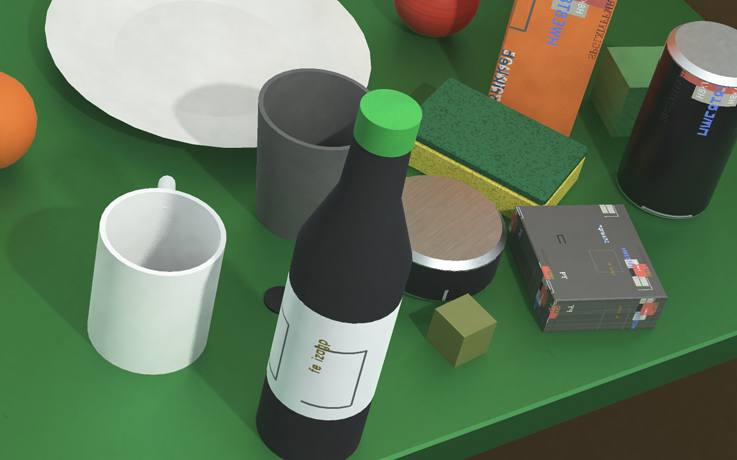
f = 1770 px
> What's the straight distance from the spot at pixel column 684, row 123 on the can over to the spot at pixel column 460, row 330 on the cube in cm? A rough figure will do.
22 cm
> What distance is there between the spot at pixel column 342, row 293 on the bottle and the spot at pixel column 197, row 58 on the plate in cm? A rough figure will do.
37 cm
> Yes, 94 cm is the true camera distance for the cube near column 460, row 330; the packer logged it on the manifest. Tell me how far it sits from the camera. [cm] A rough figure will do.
94 cm
